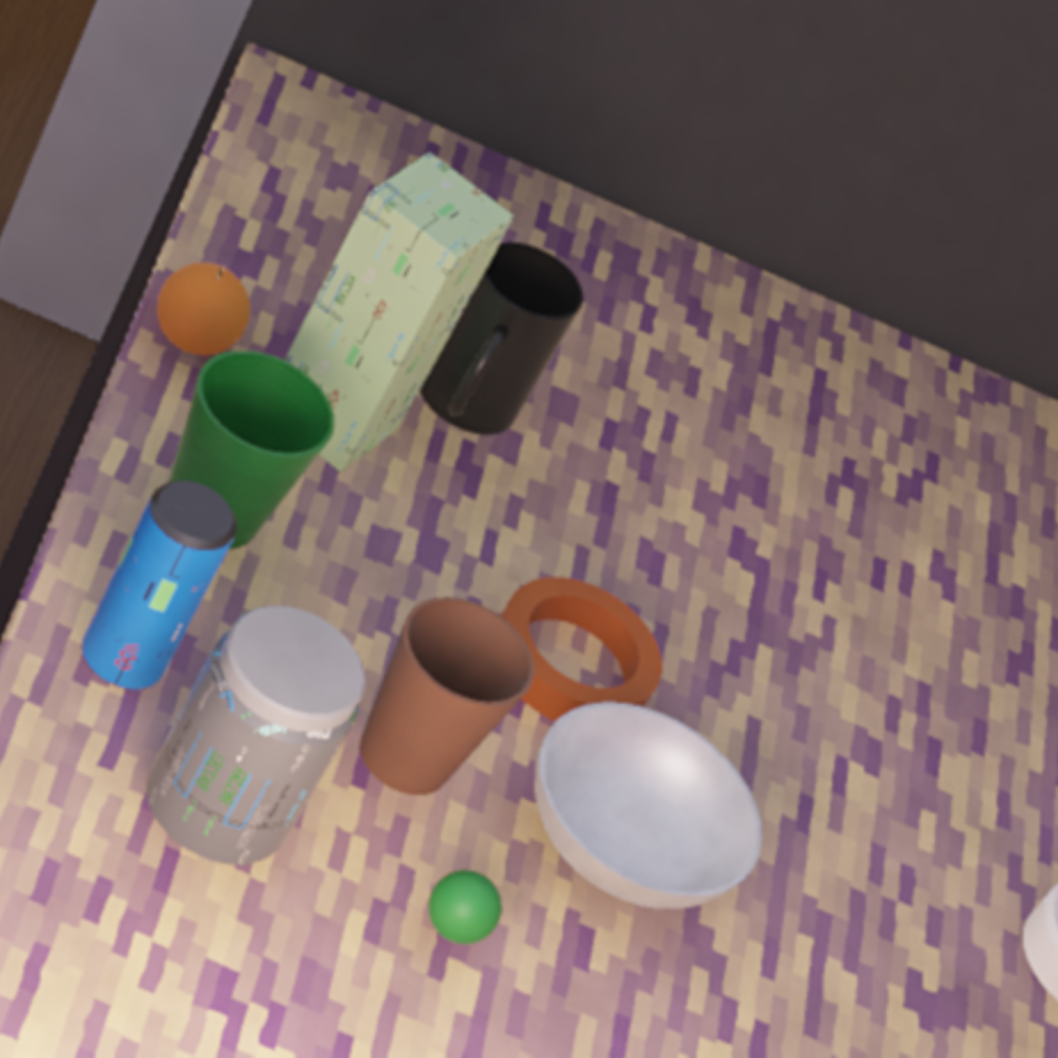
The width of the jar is 9 centimeters.
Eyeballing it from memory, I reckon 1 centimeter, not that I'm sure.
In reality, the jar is 9 centimeters wide.
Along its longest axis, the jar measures 15 centimeters.
